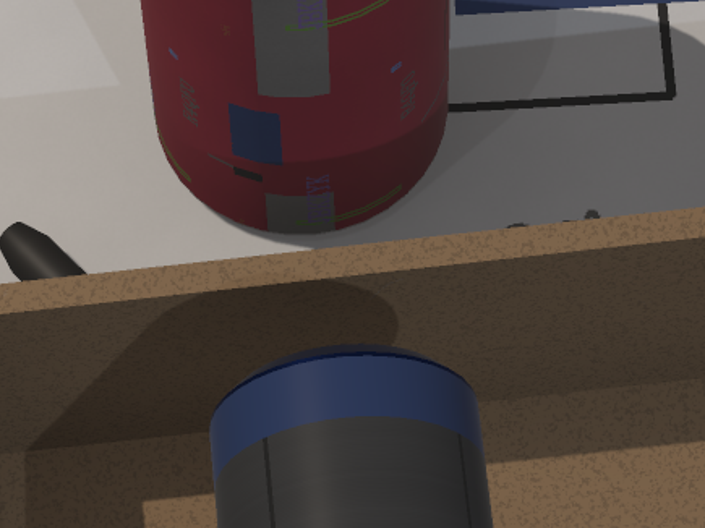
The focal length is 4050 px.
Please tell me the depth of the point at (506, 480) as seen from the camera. 87.6 centimeters
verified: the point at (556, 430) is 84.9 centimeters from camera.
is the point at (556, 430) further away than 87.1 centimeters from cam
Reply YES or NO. NO
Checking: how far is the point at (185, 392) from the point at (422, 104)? 7.8 centimeters
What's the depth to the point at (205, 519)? 84.1 centimeters
